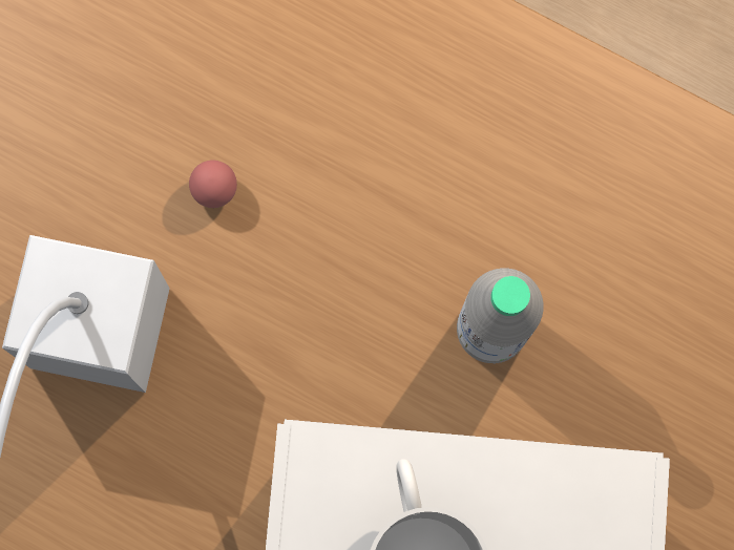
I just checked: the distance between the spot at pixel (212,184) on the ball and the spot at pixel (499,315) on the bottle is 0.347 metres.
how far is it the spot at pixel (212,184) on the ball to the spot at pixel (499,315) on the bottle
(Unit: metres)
0.347 metres, going by the figure you gave.

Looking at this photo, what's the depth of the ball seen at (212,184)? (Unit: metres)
The camera is 1.661 metres from the ball seen at (212,184).

